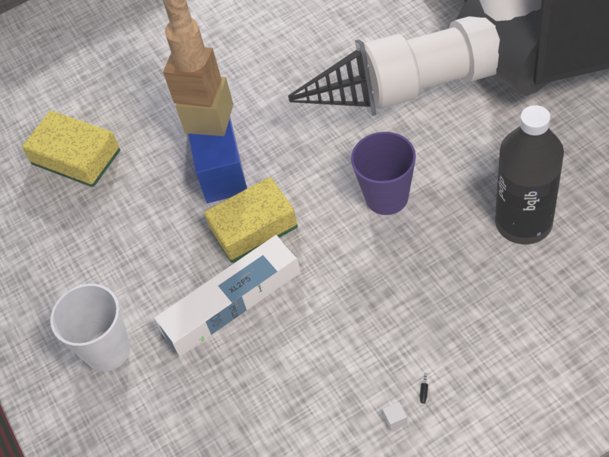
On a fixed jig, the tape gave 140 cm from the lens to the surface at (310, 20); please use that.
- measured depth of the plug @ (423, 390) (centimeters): 106
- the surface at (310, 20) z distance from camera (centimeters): 140
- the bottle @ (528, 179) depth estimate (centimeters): 105
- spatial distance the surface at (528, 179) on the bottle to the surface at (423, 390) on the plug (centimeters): 25
